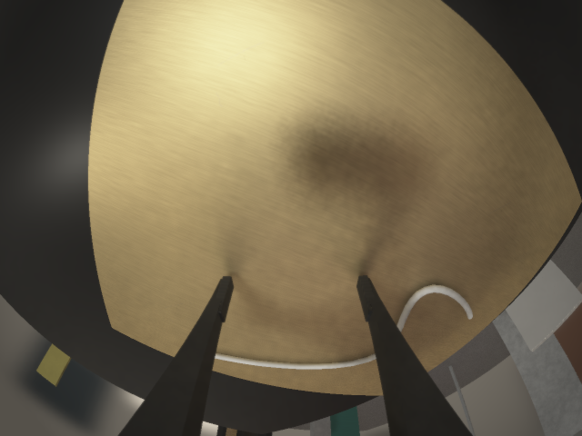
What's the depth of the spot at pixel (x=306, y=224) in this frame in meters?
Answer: 0.131 m
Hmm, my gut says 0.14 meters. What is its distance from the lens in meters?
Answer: 0.131 m
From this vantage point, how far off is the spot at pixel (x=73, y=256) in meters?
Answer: 0.157 m
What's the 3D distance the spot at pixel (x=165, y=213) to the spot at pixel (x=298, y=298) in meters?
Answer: 0.105 m
